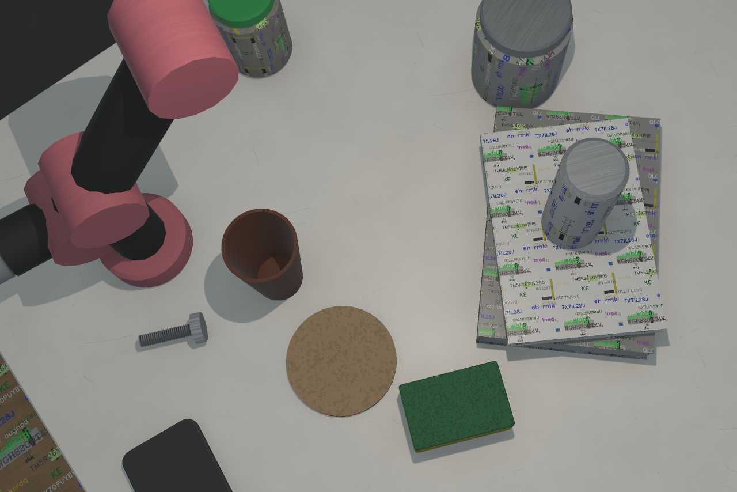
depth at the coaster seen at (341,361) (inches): 33
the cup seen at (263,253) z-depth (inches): 34
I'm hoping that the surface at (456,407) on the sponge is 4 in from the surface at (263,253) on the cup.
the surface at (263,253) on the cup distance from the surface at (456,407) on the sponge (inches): 9
